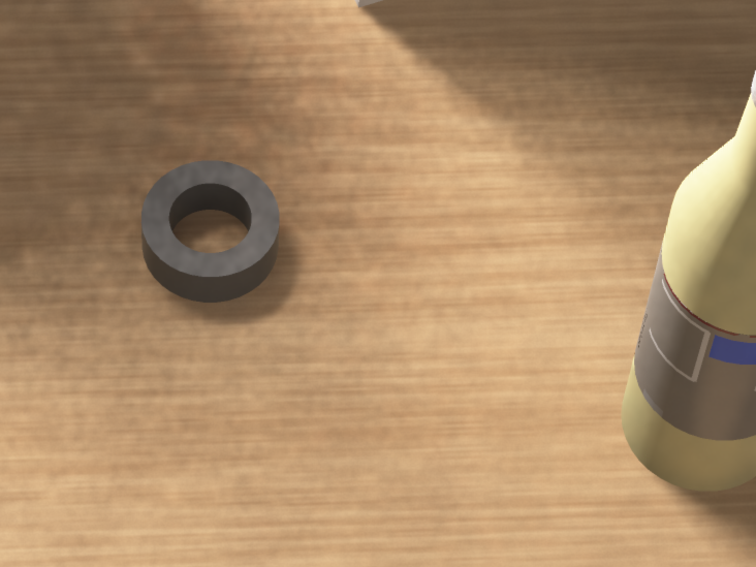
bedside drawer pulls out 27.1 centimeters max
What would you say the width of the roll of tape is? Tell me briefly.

The span of the roll of tape from edge to edge is 5.2 centimeters.

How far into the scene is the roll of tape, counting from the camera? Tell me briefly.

The depth of the roll of tape is 113.5 centimeters.

